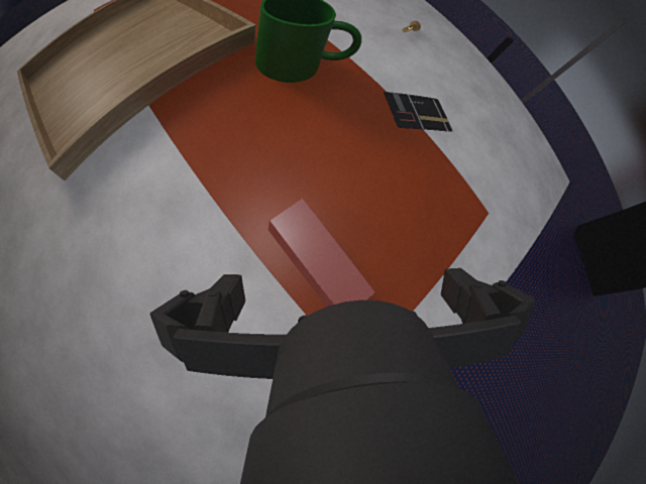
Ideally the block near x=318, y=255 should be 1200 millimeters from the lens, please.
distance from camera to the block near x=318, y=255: 193 millimeters
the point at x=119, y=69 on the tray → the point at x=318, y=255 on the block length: 313 millimeters
